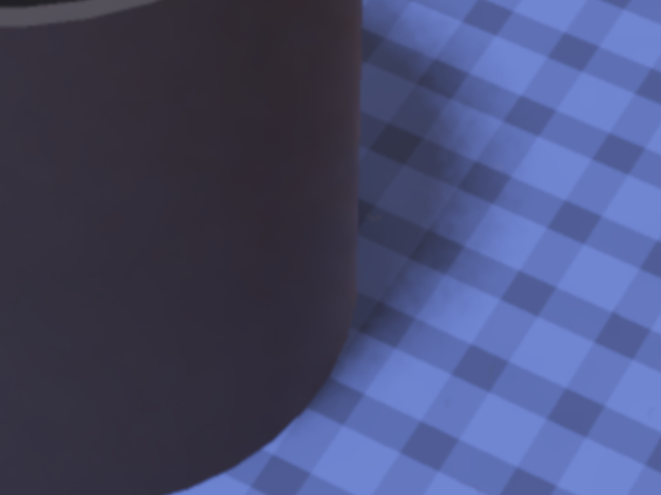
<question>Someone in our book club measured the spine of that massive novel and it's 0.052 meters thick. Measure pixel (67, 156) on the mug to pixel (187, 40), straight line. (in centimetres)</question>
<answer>approximately 2.4 centimeters</answer>
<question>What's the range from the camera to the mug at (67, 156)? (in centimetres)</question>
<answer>approximately 32.2 centimeters</answer>
